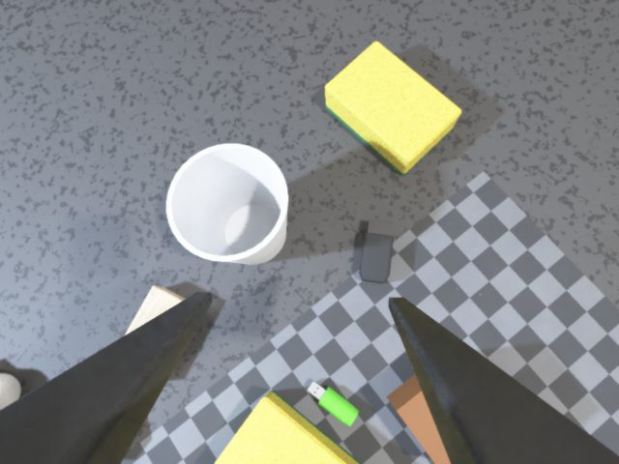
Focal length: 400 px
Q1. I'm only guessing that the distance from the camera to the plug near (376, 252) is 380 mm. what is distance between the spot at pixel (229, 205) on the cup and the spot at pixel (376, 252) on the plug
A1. Approx. 127 mm.

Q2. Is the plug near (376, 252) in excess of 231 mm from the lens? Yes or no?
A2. Yes.

